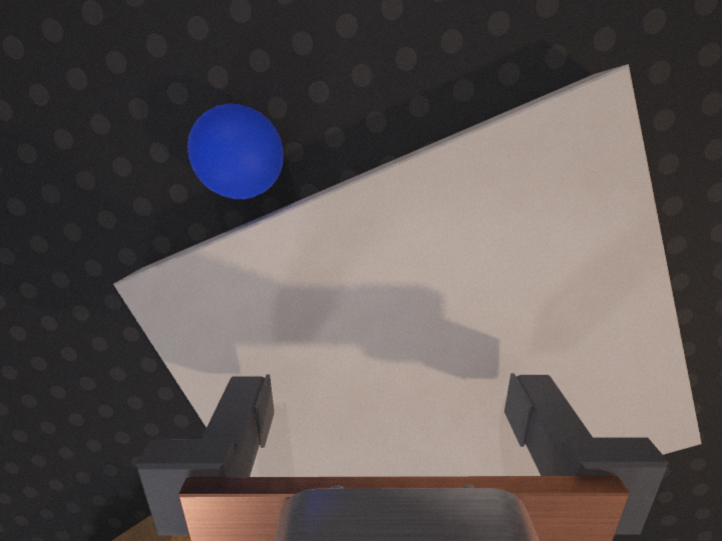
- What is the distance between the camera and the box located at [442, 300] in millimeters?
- Around 157mm
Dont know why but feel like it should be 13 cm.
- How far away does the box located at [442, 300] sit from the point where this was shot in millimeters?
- Around 157mm
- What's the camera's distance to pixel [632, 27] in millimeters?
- Around 146mm
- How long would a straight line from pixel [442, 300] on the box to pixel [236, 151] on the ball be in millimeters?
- Around 94mm
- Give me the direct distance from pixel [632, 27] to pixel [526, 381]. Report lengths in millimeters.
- Around 136mm
